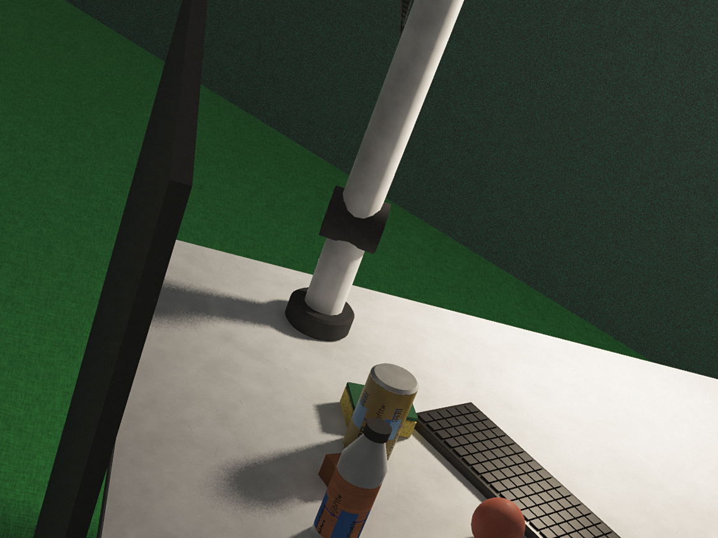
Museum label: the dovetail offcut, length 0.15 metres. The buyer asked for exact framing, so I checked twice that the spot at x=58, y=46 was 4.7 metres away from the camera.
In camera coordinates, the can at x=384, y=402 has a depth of 1.59 metres.
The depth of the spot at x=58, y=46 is 4.7 metres.
